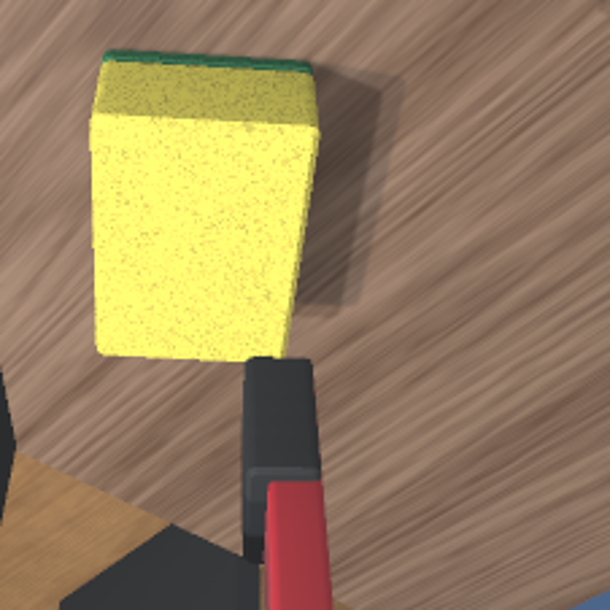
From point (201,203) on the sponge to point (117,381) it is 14 cm.
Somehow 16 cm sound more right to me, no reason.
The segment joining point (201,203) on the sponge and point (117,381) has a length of 14 cm.
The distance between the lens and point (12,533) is 178 cm.
